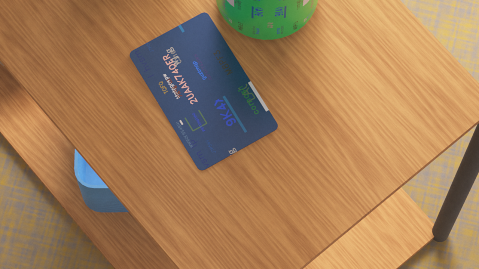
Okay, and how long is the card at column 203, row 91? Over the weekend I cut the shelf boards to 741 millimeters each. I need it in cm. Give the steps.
Depth ~ 96.3 cm
Edge pixels: (167, 31), (240, 150)
Size in the image = sqrt((240 - 167)**2 + (150 - 31)**2) = 140 px
Focal length ~ 1630 px
Real size = depth * size in the image / focal length = 96.3 * 140 / 1630 = 8.3 cm
